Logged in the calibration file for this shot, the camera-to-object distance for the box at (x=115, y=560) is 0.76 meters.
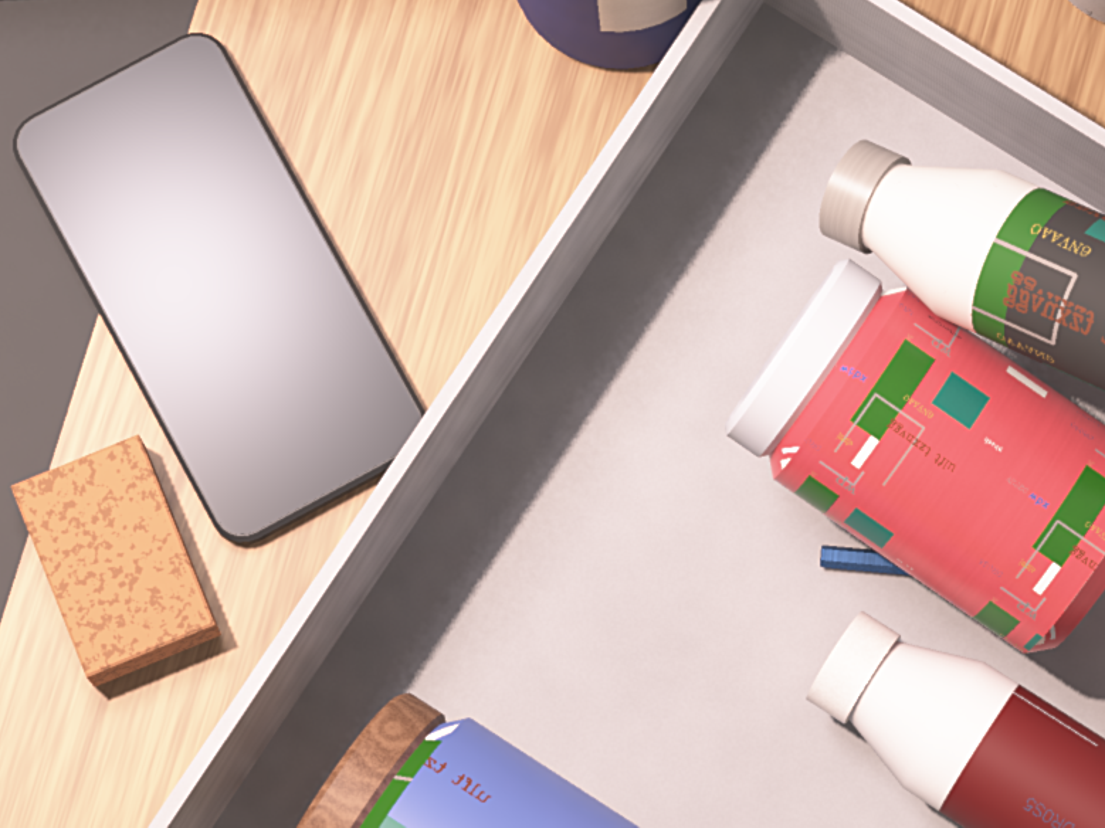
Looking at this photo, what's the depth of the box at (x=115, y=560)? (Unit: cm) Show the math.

Depth ≈ 76.0 cm, as given
There's nothing to calculate: the depth is 76.0 cm.
